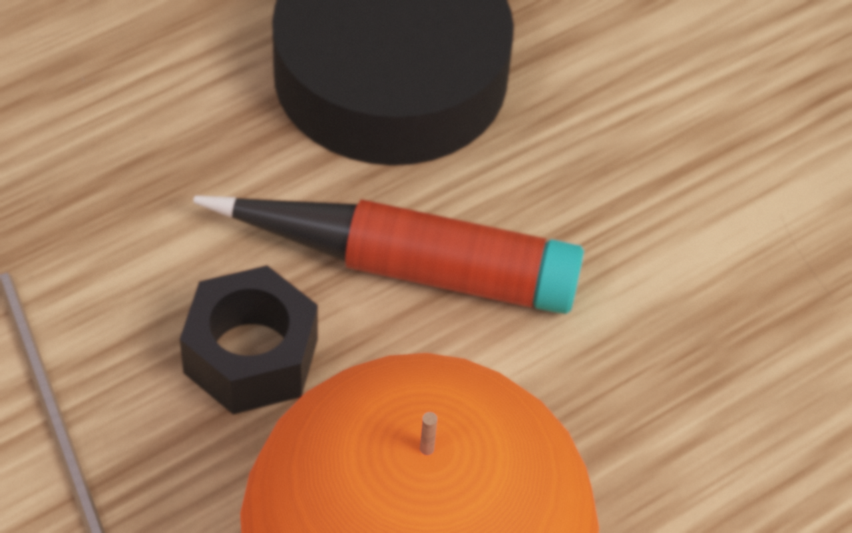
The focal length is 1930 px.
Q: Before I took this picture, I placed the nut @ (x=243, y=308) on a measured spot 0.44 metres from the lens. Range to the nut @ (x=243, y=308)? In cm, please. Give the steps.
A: Depth: about 44.0 cm, as given
No estimate is needed, so the answer is 44.0 cm.
